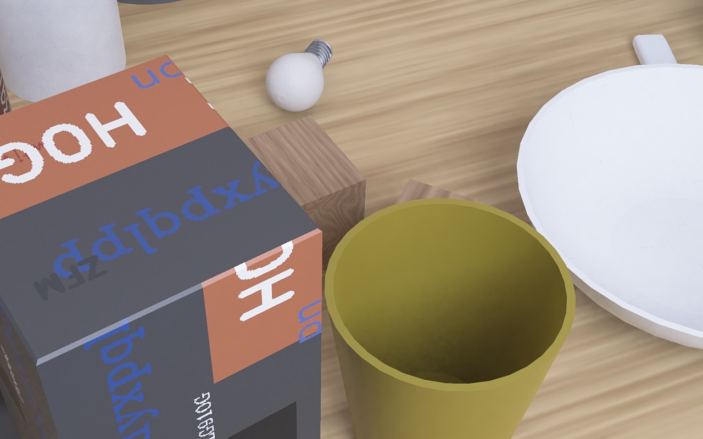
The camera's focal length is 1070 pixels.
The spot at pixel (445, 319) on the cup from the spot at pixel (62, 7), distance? Roughly 25.2 centimeters.
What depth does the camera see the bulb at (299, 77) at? 55 centimeters, roughly.
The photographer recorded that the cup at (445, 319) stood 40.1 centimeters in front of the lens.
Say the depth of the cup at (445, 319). It's 40.1 centimeters away.
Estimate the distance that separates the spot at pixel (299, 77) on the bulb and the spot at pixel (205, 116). It comes to 26.2 centimeters.
